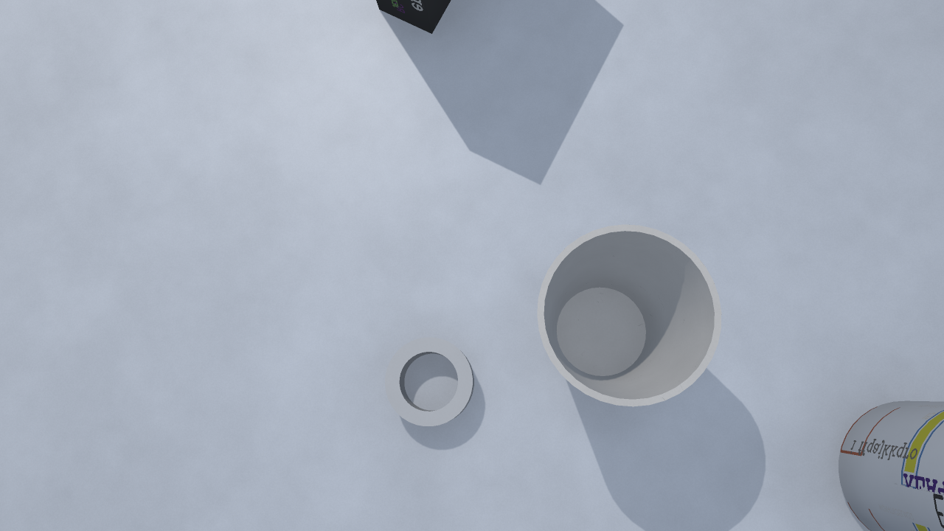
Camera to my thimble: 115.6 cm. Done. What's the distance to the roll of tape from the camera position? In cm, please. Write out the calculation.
Actual size ≈ 4.8 cm
Edges: (385, 381), (473, 381)
Size in pixels = 473 - 385 = 88 px
Focal length ≈ 710 px
Depth = focal length · actual size / size in pixels = 710 · 4.8 / 88 = 38.7 cm
